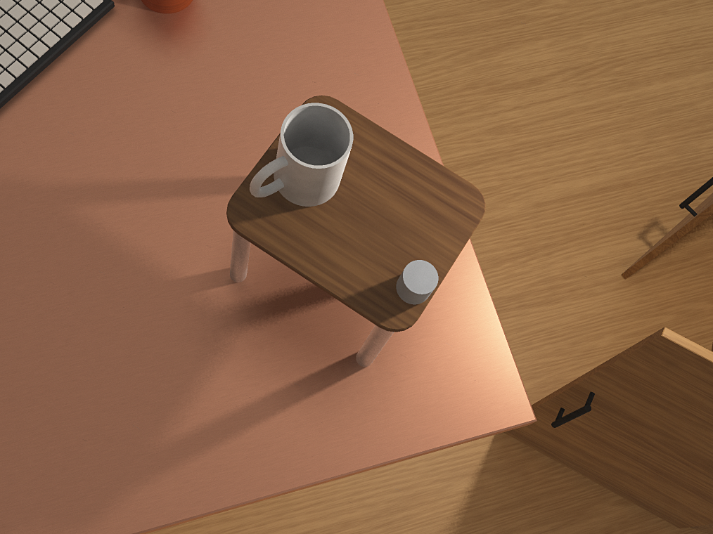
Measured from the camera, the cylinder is 89.8 centimetres away.
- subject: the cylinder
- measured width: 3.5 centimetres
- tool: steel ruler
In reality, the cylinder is 3.5 centimetres wide.
